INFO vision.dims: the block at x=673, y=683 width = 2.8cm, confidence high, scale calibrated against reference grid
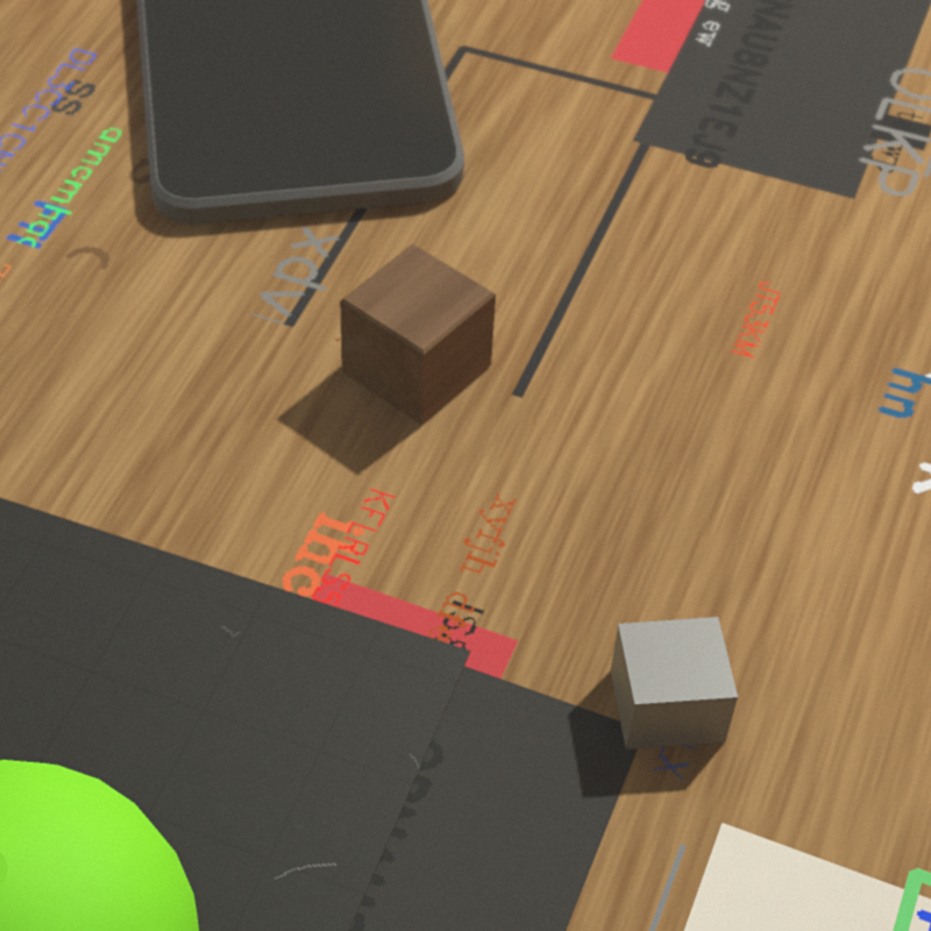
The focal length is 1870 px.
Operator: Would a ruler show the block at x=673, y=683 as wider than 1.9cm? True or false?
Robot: True.
